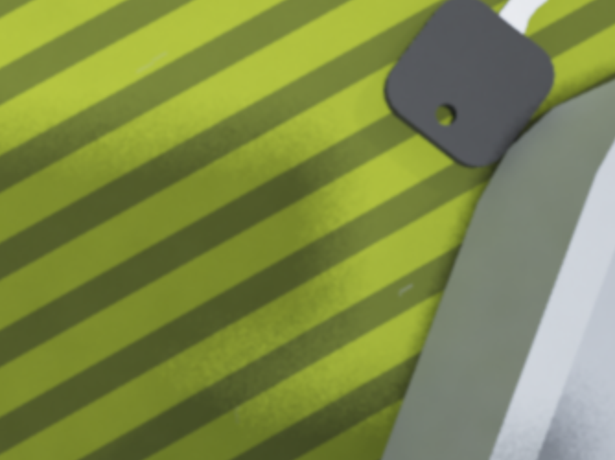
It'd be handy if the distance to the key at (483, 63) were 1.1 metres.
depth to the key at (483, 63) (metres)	0.187
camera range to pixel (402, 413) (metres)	0.184
